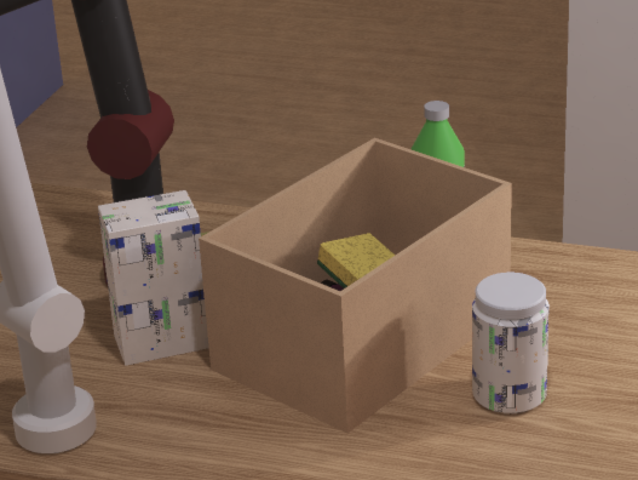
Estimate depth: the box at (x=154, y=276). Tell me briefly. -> Around 1.8 m.
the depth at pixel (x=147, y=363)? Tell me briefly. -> 1.85 m from the camera.
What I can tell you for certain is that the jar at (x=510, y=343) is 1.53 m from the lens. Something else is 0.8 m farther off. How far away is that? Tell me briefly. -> That would be 2.33 m.
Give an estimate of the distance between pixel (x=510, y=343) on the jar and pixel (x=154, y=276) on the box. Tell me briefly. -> 0.37 m
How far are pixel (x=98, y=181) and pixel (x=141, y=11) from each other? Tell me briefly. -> 1.11 m
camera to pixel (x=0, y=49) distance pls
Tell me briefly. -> That's 4.09 m.
